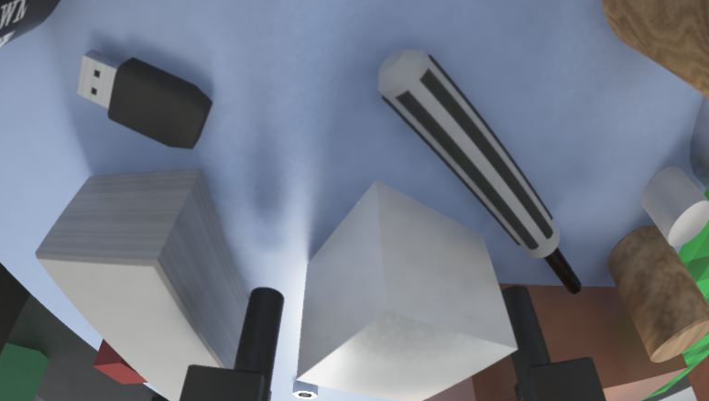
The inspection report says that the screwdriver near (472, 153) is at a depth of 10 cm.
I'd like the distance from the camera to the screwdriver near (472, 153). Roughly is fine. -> 10 cm
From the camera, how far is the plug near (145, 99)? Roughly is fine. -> 9 cm
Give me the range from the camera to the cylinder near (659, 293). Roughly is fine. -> 12 cm
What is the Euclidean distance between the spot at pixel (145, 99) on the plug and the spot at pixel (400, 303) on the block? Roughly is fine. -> 9 cm
